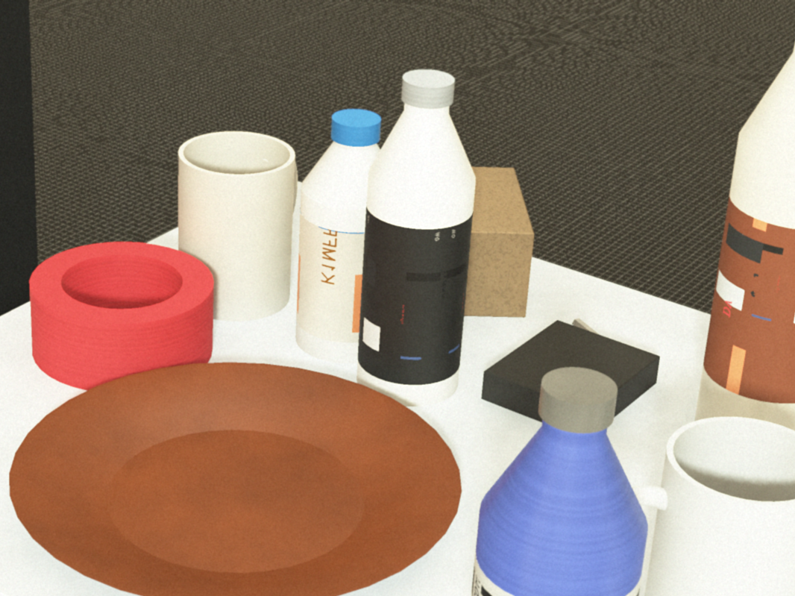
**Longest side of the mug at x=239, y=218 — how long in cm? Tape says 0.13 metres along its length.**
13 cm

